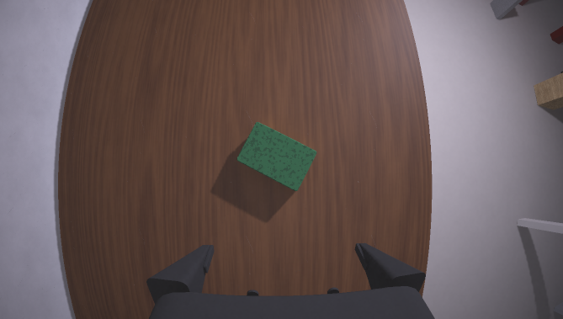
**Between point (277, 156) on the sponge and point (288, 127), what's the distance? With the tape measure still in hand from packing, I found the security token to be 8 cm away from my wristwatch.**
Straight line: 6 cm.

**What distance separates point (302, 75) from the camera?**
It's roughly 38 cm from the lens.

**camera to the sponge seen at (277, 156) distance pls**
33 cm or so.

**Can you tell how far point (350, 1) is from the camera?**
That's 39 cm.

